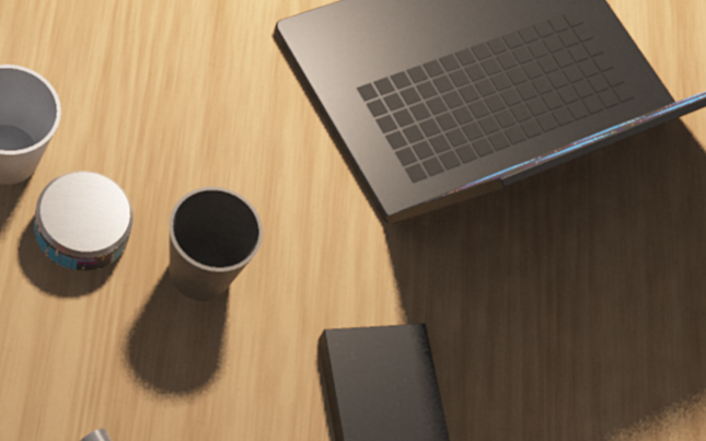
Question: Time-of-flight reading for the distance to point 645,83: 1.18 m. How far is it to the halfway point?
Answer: 0.59 m.

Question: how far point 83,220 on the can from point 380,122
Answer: ~0.25 m.

